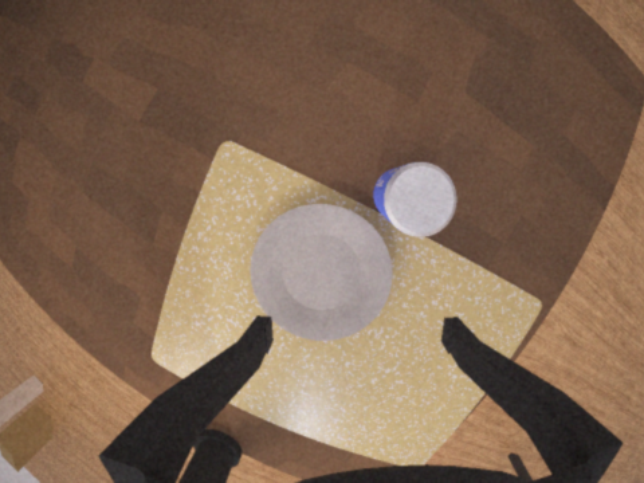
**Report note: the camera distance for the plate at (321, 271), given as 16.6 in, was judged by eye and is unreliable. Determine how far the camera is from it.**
15.9 in, roughly.

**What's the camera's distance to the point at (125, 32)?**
I'd say 14.5 in.

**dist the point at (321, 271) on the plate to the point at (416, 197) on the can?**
Around 7.1 in.

